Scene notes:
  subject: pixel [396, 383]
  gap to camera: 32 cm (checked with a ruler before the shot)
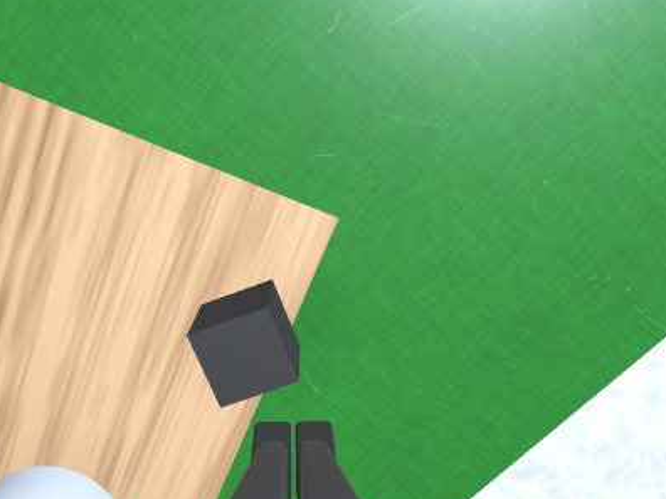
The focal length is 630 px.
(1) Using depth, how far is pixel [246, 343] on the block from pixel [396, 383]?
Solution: I get 9 cm.
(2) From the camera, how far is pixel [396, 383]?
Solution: 32 cm.
